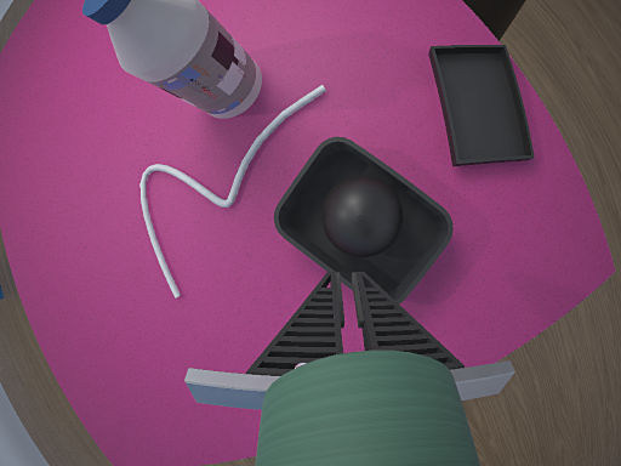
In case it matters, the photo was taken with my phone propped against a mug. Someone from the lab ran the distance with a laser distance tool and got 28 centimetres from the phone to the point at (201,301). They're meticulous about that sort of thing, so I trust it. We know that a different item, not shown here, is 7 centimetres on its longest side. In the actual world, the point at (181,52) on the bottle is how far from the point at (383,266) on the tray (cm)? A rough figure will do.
21
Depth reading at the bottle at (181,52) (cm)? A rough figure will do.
15
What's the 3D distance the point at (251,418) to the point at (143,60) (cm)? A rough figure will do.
33
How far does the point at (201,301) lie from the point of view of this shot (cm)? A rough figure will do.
28
